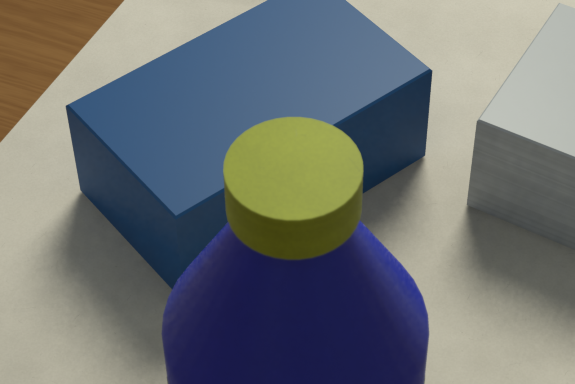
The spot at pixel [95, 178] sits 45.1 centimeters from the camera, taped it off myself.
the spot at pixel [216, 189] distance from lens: 41.7 centimeters
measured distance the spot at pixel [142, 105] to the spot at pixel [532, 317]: 13.3 centimeters
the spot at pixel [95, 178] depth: 45.1 centimeters
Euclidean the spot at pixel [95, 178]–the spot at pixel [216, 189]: 5.2 centimeters
